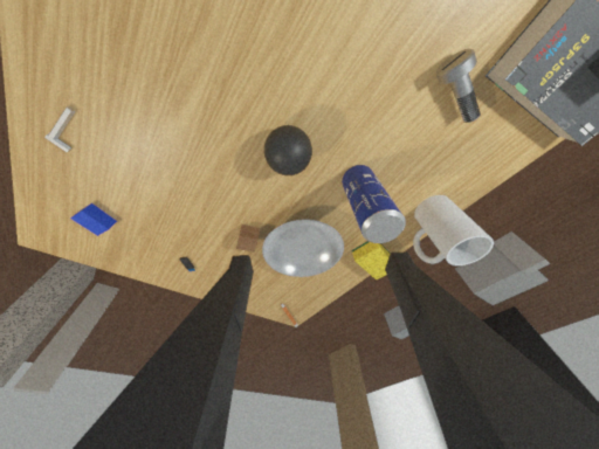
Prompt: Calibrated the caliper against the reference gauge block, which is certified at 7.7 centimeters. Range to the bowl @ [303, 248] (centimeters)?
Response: 46.3

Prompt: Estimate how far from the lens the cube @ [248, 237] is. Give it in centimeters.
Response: 39.5

